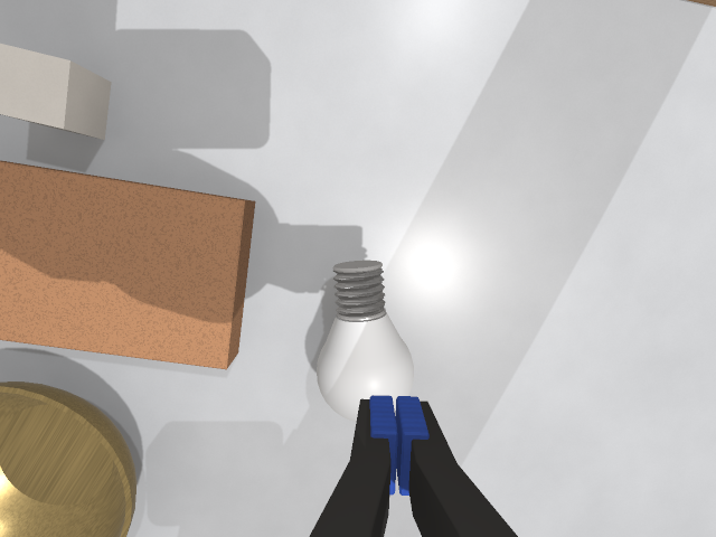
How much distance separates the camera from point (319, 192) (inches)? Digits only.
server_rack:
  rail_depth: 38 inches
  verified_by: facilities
8.1
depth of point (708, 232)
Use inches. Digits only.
8.6
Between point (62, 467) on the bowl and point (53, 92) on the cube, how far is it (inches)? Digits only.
8.2
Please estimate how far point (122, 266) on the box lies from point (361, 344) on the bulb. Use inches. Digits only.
4.9
